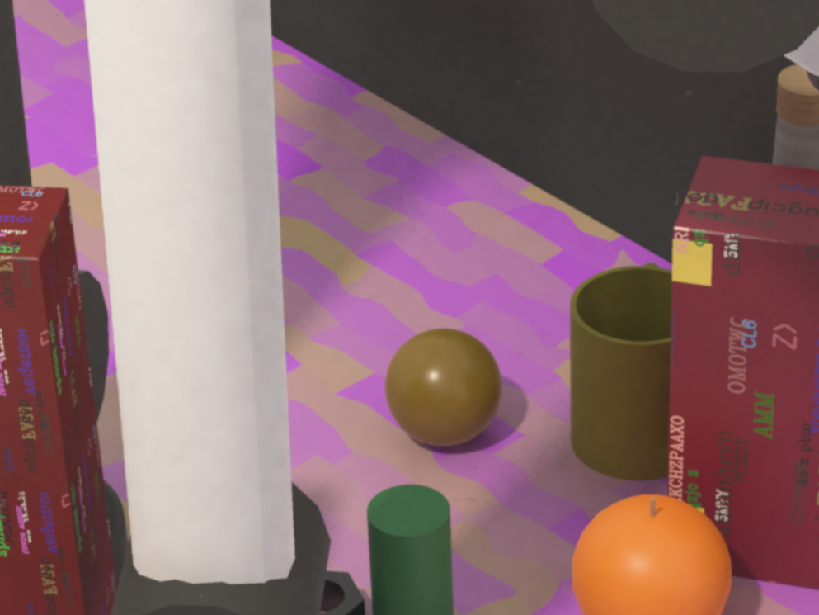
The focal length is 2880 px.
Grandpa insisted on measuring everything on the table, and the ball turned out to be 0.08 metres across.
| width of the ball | 0.08 metres. |
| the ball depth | 1.95 metres. |
